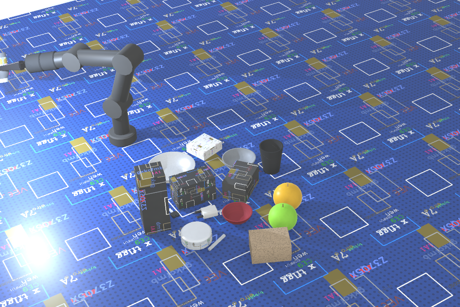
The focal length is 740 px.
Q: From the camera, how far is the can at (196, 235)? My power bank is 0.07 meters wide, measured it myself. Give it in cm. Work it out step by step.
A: Physical span: about 8.4 cm
Edge pixels: (180, 235), (212, 235)
Apparent span = 212 - 180 = 32 px
Depth = focal length * physical span / apparent span = 740 * 8.4 / 32 = 194.2 cm
